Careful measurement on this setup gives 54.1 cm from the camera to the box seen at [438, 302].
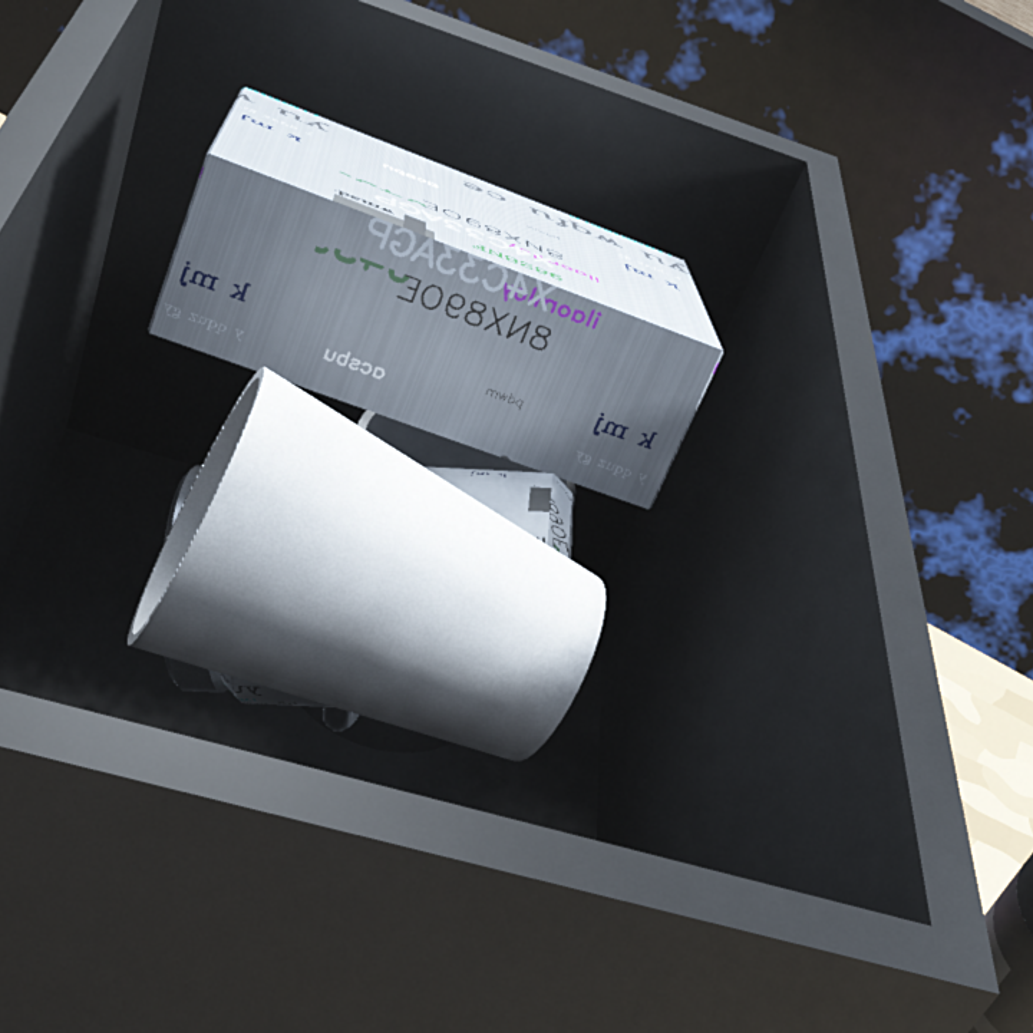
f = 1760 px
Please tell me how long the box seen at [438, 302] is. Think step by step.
Depth = 54.1 cm, as given
Opposite edges: (189, 207), (704, 391)
Size in the image = √((704 - 189)² + (391 - 207)²) = 547 px
Physical size = depth · size in the image / focal length = 54.1 · 547 / 1760 = 16.8 cm
